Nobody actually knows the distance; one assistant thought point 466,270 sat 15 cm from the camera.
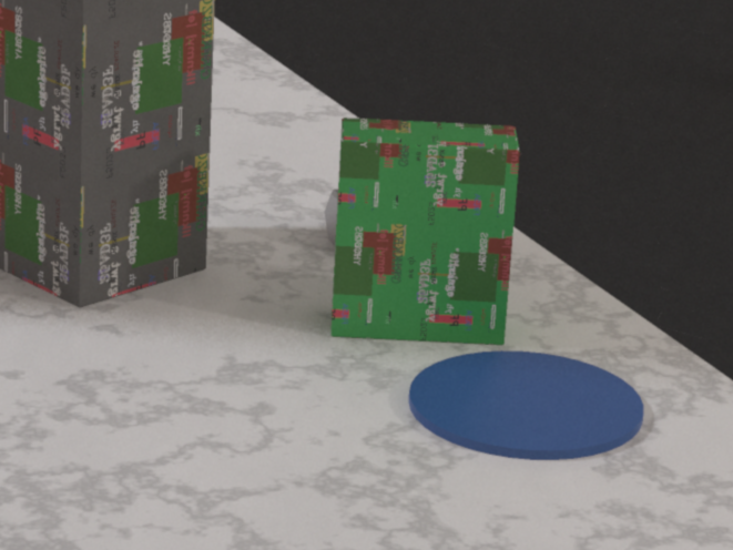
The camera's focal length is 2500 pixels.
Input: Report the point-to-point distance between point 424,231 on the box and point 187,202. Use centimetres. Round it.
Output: about 11 cm
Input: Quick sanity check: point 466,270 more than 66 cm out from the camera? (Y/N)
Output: Y
